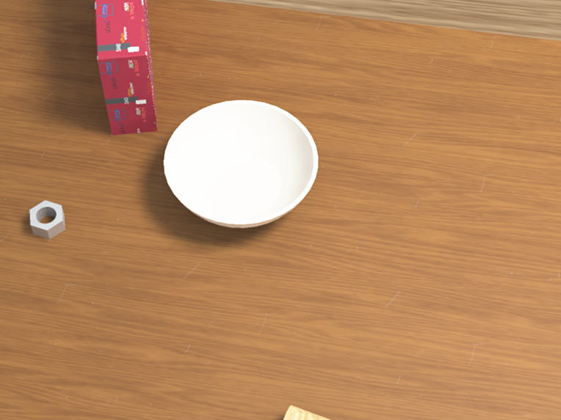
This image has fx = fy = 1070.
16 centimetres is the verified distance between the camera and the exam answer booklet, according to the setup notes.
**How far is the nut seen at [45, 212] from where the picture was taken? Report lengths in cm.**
86.7

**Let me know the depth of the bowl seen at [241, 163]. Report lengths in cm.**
89.9

